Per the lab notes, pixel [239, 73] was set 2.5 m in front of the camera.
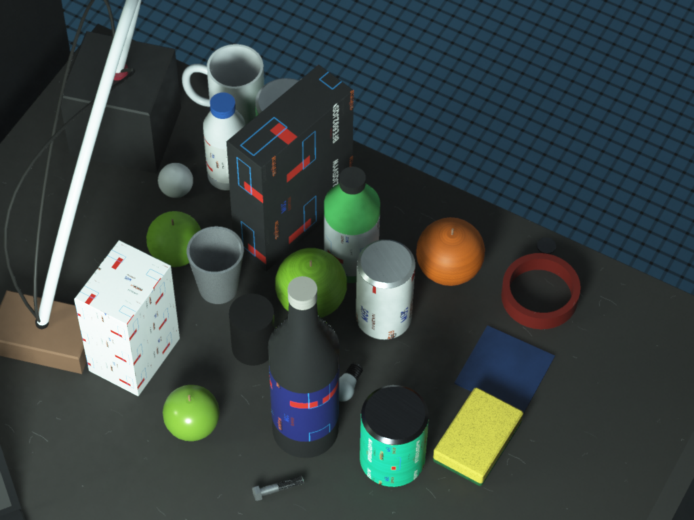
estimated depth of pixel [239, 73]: 2.5 m
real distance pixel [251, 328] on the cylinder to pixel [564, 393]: 0.4 m
